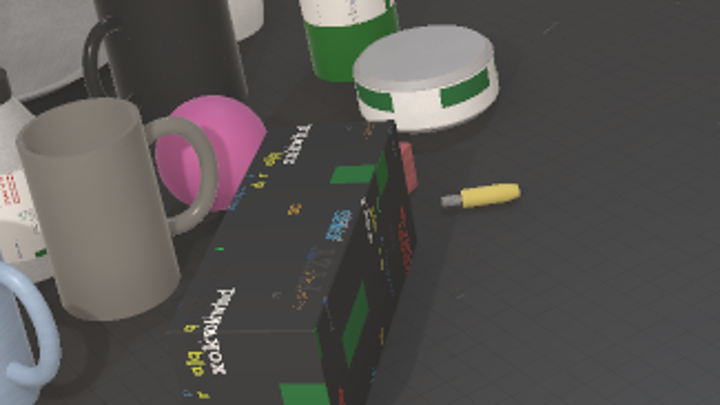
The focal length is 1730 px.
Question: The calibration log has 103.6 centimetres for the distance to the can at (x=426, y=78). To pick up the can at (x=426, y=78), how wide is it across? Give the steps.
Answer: Distance ≈ 103.6 cm, as given
Opposite edges: (357, 93), (496, 65)
Apparent size = √((496 - 357)² + (93 - 65)²) = 142 px
Actual size = distance · apparent size / focal length = 103.6 · 142 / 1730 = 8.5 cm
